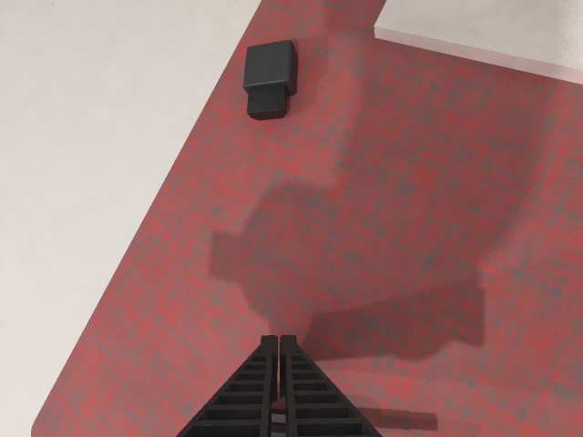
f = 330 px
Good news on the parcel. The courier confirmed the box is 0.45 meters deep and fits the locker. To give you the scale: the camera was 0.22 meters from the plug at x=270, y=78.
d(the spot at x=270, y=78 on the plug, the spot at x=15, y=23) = 0.32 meters
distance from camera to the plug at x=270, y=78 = 0.22 meters
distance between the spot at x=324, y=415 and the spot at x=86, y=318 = 0.21 meters
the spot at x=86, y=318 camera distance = 0.25 meters
